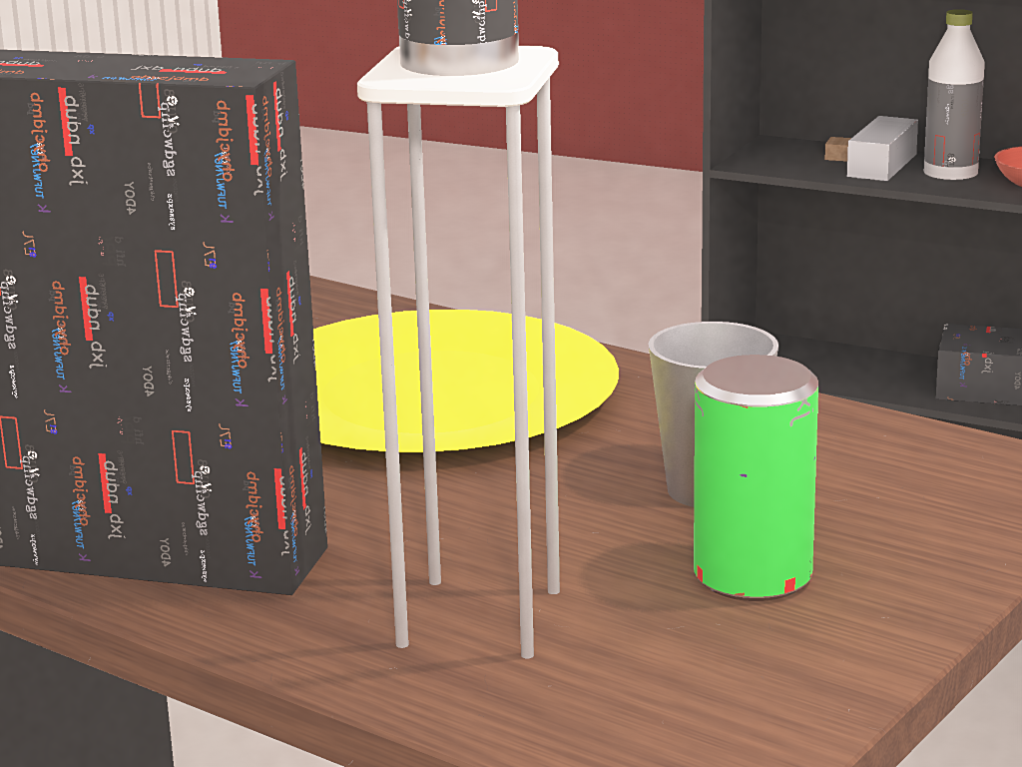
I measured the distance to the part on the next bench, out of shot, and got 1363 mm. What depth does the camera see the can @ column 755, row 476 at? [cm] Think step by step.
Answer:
Physical size: about 13.4 cm
Edge pixels: (754, 600), (756, 355)
Apparent size = sqrt((756 - 754)^2 + (600 - 355)^2) = 245 px
Focal length: about 2100 px
Distance = focal length * physical size / apparent size = 2100 * 13.4 / 245 = 114.9 cm
